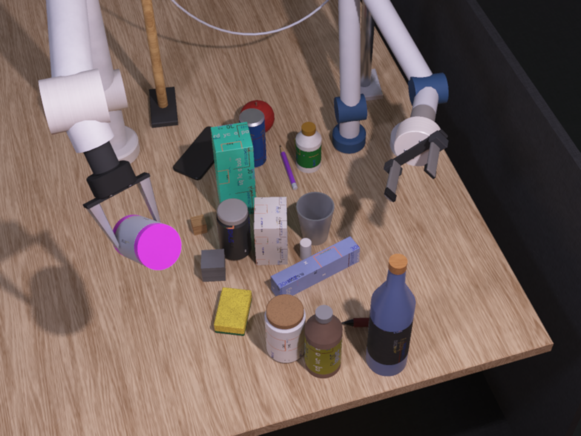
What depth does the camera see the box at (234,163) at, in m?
1.89 metres
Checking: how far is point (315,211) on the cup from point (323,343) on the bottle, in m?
0.37 metres
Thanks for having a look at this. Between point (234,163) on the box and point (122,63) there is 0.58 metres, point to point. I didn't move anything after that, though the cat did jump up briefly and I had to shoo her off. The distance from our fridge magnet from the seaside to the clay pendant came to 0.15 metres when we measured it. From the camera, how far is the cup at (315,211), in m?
1.96 metres
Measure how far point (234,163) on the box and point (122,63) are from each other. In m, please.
0.58 metres
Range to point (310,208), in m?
1.95 metres
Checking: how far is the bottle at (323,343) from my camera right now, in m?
1.68 metres
